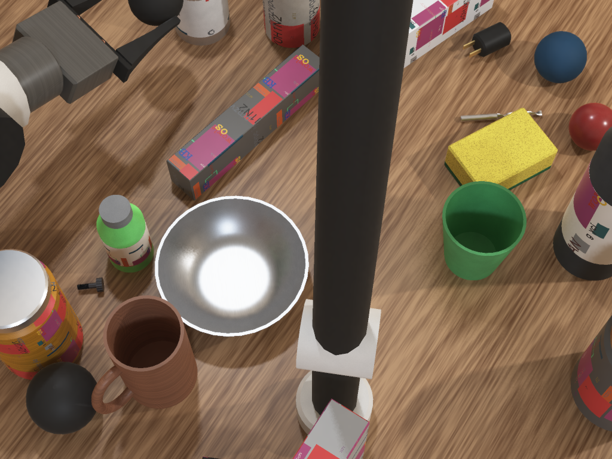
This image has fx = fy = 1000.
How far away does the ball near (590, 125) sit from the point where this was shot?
103.9 centimetres
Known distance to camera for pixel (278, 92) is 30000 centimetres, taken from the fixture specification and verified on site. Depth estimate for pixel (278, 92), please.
It looks closer to 106.2 centimetres, so I'd double-check that 30000 centimetres.
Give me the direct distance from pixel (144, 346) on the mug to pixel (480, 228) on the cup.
36.1 centimetres
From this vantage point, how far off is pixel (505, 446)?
93.7 centimetres
